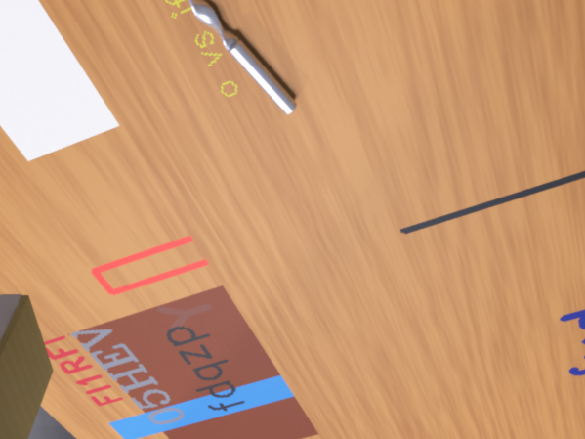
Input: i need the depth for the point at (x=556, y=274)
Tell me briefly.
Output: Along the camera's viewing axis, the point at (x=556, y=274) is 10 in out.
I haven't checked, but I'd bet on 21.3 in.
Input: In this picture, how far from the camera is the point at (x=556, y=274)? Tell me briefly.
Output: The point at (x=556, y=274) has a depth from the camera of 10 in.
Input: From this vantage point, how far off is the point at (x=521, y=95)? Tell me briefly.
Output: The camera sees the point at (x=521, y=95) at a depth of 8 in.
